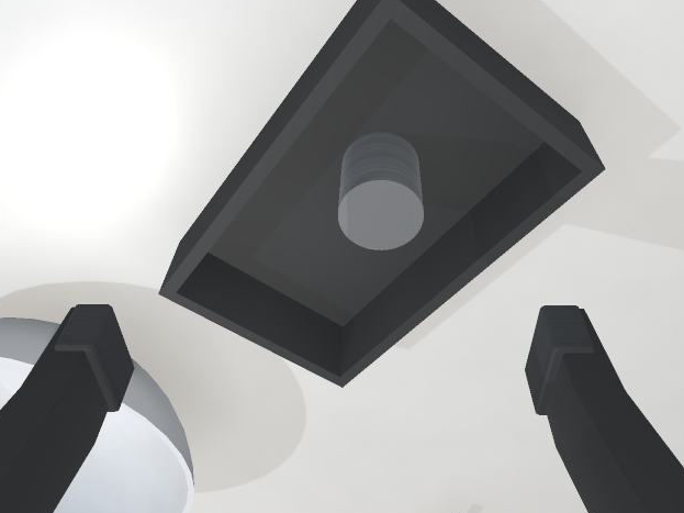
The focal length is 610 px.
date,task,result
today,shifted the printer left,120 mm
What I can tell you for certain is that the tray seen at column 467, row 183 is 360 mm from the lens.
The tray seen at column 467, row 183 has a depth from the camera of 360 mm.
